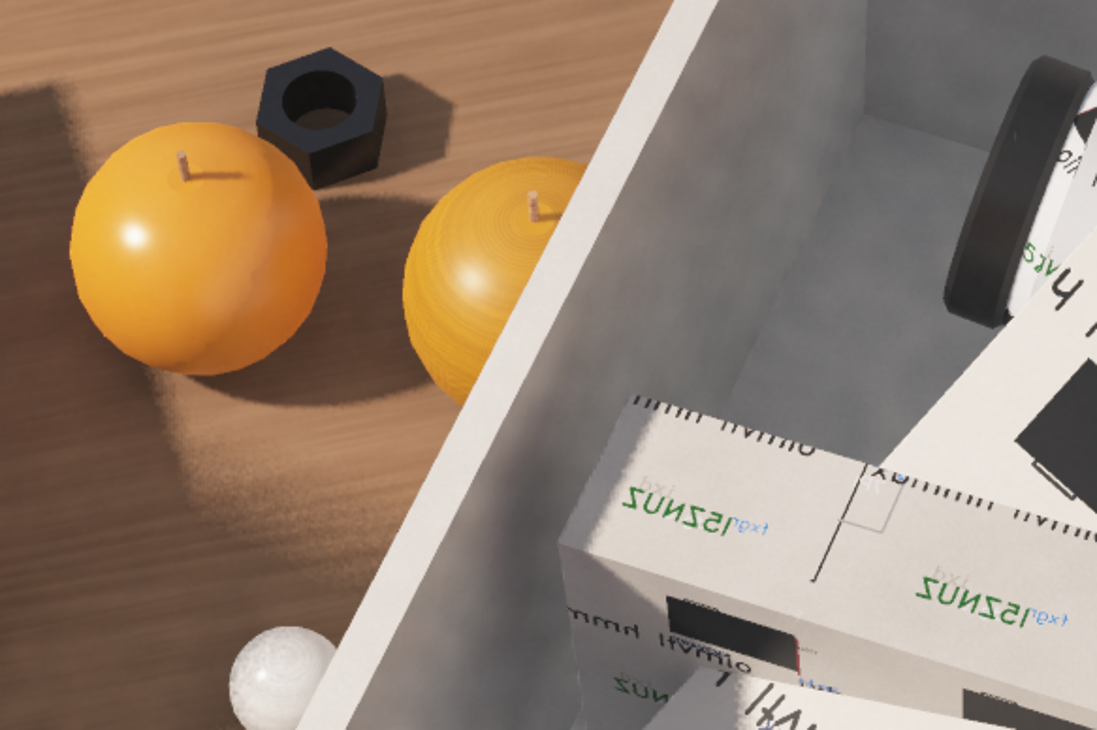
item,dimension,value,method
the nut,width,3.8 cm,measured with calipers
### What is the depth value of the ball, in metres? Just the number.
1.137

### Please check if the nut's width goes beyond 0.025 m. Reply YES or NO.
YES

